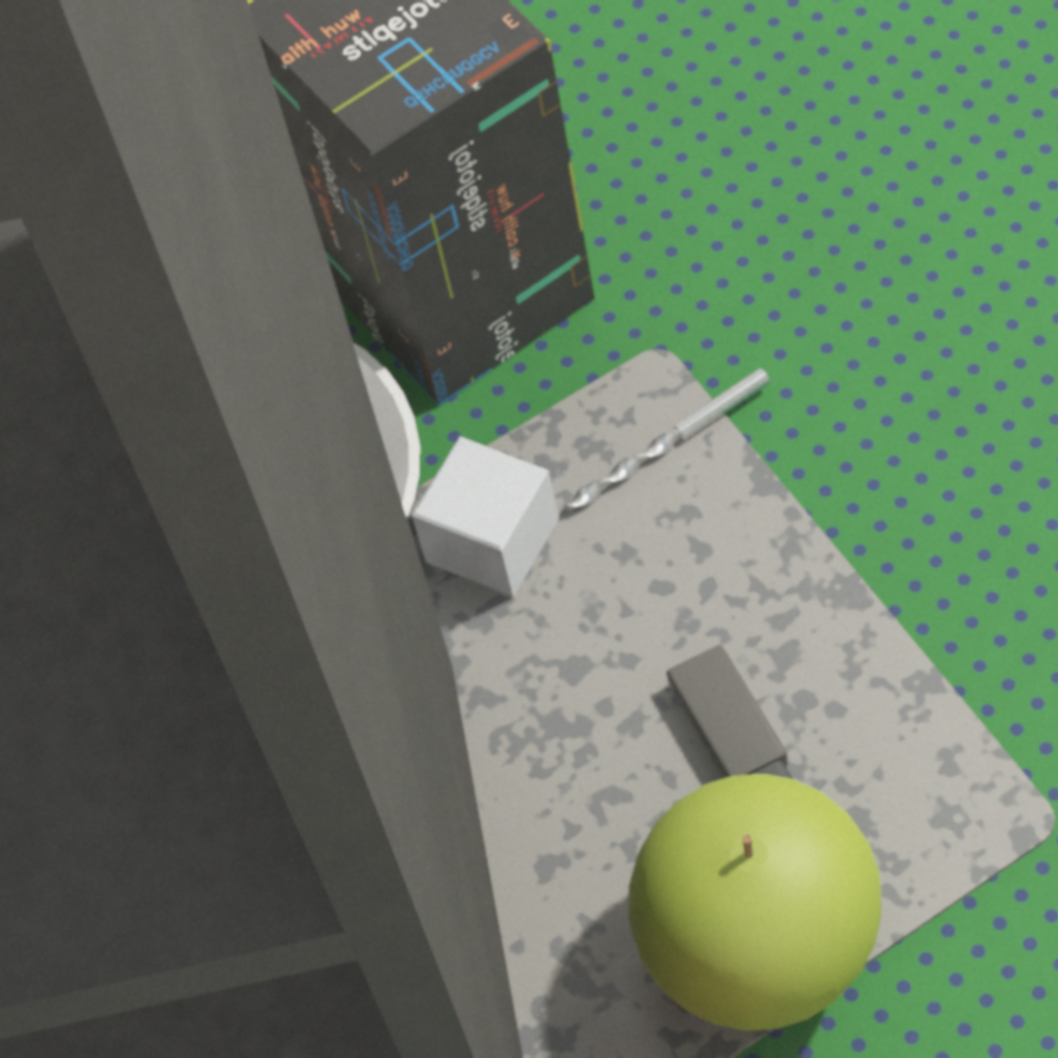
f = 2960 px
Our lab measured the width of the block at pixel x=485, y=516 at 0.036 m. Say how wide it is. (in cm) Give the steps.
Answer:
True size = 3.6 cm (as stated)
No estimate is needed, so the answer is 3.6 cm.
